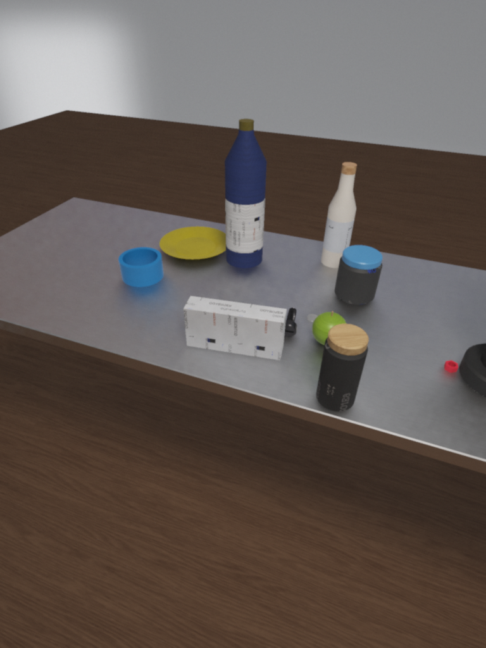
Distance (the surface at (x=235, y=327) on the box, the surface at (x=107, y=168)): 381.9 cm
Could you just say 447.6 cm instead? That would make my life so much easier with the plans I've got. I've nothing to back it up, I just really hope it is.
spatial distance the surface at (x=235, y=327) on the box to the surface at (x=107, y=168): 381.9 cm
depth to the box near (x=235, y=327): 71.6 cm
